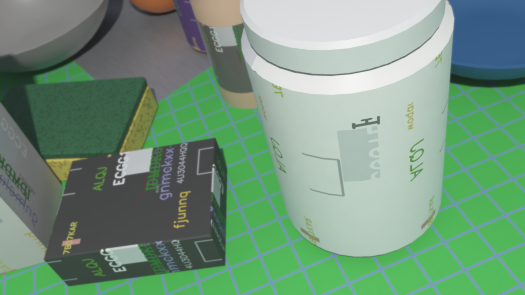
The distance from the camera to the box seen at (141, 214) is 296 millimetres.
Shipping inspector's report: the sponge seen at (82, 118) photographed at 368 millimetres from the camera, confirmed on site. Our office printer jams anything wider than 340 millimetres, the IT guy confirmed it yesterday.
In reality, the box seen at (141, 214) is 99 millimetres wide.
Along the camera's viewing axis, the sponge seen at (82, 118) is 368 millimetres out.
